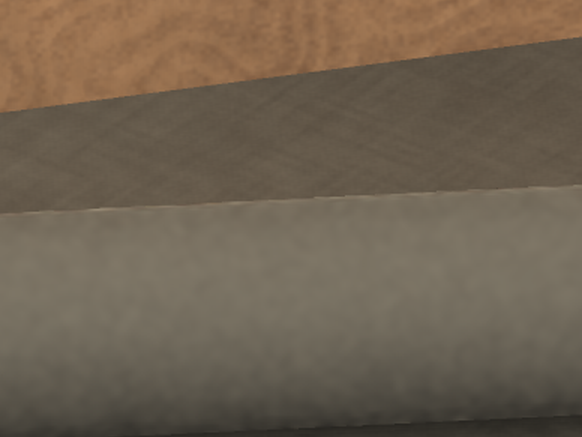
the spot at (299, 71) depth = 36 inches
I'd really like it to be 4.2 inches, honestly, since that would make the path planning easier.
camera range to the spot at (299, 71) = 36 inches
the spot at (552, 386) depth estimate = 32.9 inches
